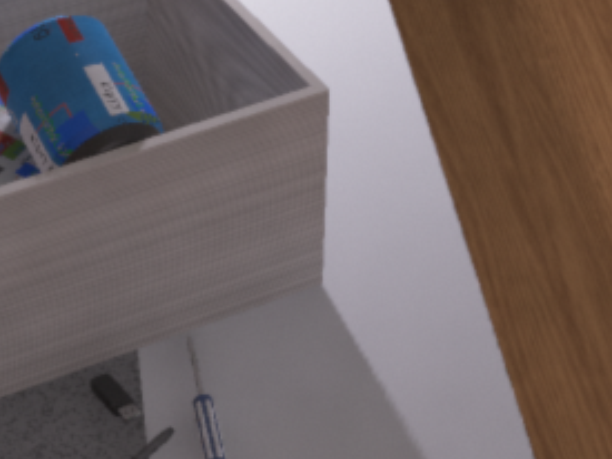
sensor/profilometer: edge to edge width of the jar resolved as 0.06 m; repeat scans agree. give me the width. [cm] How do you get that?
Actual size ≈ 6.0 cm (given)
Answer: 6.0 cm
